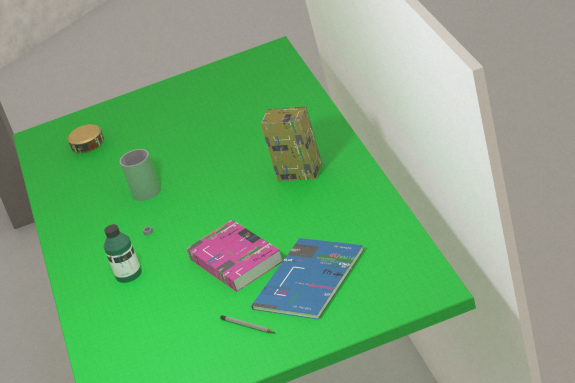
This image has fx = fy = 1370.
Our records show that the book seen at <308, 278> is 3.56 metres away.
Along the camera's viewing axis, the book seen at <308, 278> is 3.56 metres out.
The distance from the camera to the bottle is 3.72 metres.
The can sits 4.39 metres from the camera.
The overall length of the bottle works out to 0.17 metres.
